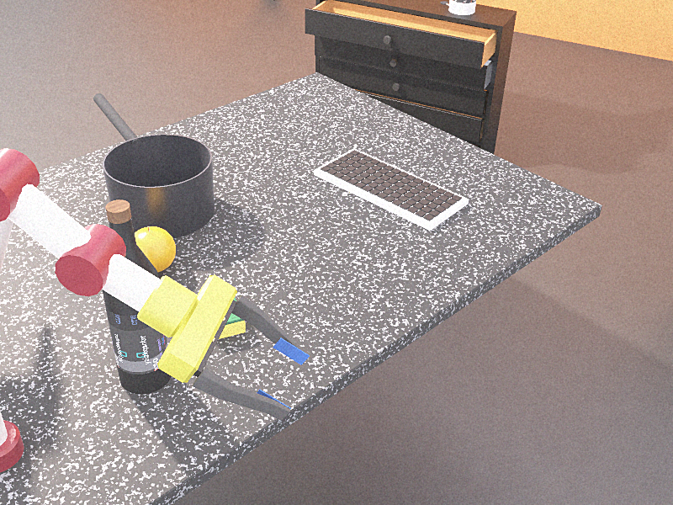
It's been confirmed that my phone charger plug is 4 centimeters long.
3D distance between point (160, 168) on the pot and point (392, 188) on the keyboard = 47 centimeters
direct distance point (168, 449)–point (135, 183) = 67 centimeters
